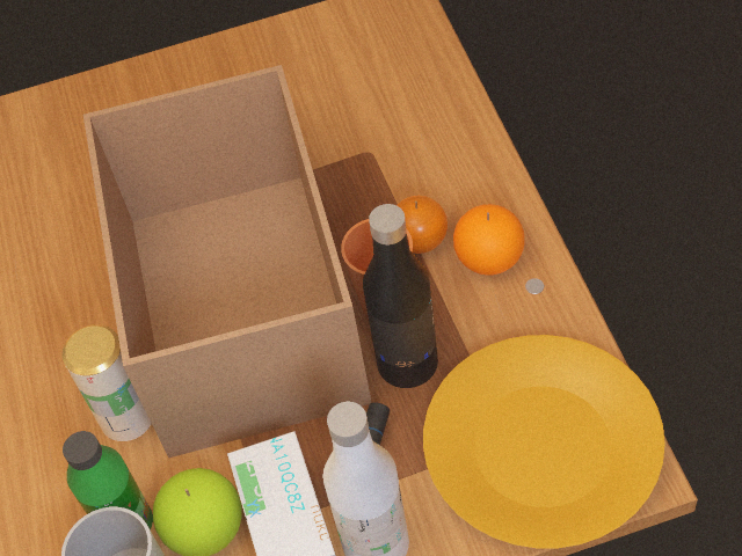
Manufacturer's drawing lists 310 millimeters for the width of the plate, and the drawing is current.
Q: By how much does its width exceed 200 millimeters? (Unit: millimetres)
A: That would be 110 millimeters.
